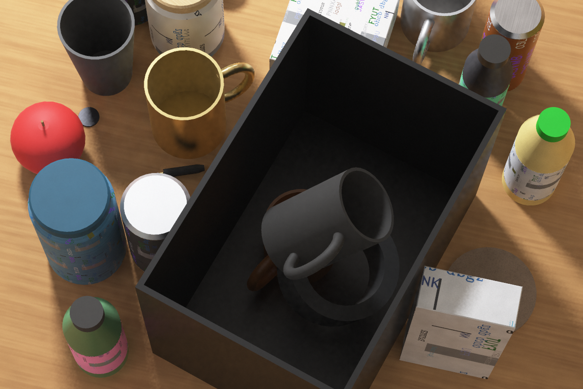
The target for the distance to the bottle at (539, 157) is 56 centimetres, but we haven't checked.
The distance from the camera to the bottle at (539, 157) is 149 centimetres.
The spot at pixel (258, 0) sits 167 centimetres from the camera.
